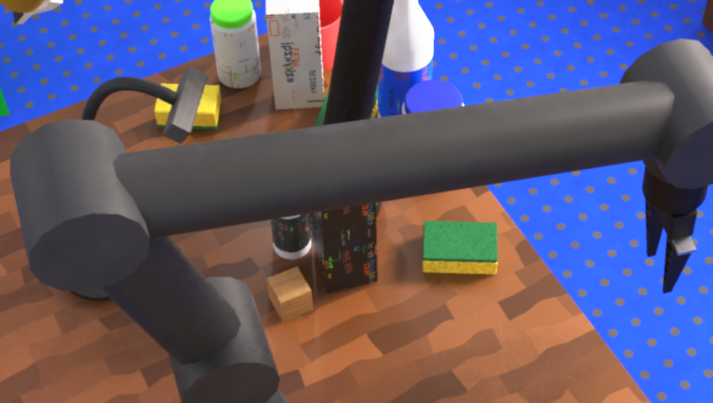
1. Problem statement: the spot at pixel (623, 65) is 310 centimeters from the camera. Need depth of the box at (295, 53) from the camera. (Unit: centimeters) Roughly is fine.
183 centimeters
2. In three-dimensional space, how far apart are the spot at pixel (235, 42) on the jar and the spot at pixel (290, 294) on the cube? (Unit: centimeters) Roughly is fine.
40 centimeters
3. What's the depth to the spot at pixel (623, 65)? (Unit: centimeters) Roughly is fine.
310 centimeters
